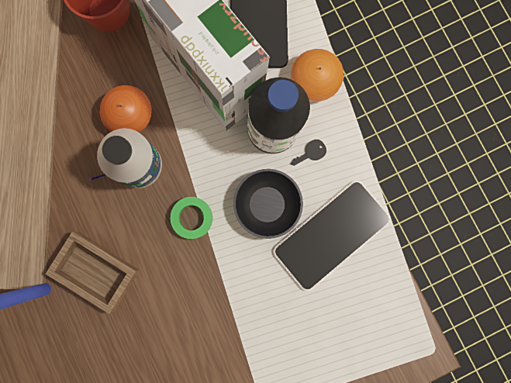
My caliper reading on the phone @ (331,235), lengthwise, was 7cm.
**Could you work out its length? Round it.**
The answer is 7cm.

